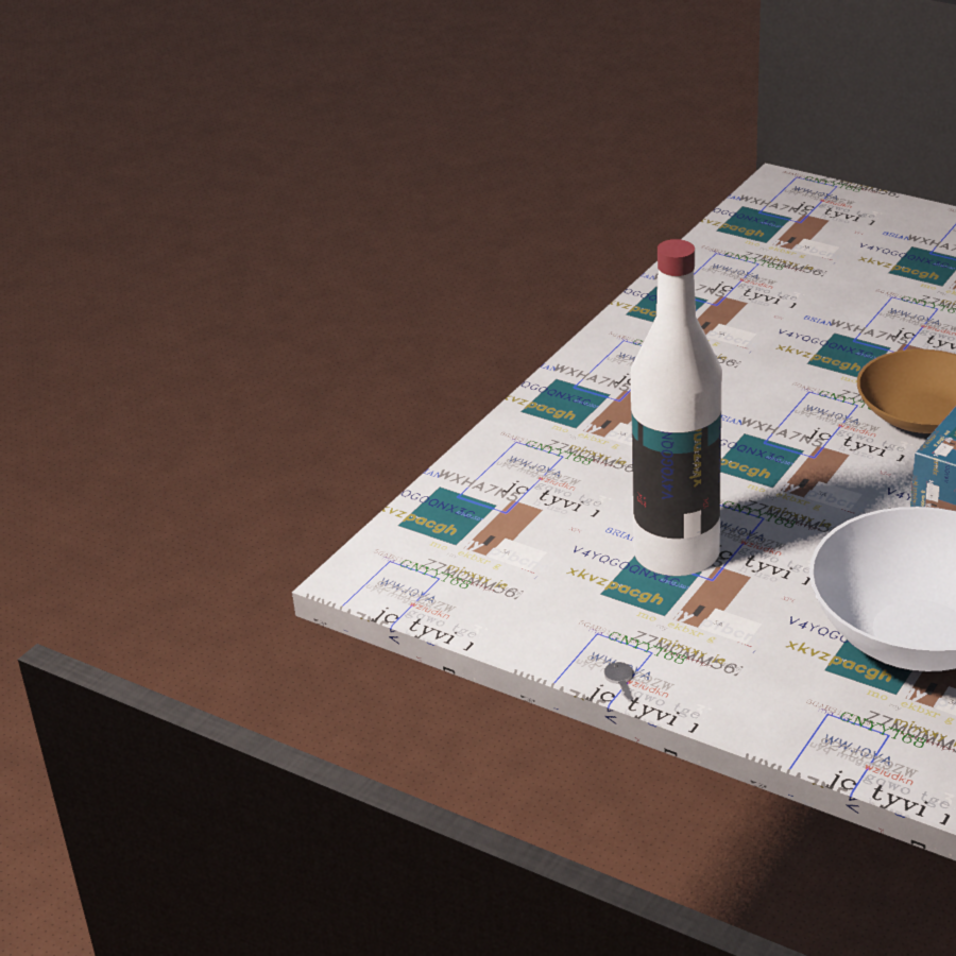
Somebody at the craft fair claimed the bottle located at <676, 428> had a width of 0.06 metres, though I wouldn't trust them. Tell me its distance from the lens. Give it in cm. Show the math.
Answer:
Physical span ≈ 7.5 cm
Edges: (631, 407), (721, 407)
Span in pixels = 721 − 631 = 90 px
Focal length ≈ 1930 px
Distance = focal length × physical span / span in pixels = 1930 × 7.5 / 90 = 160.8 cm
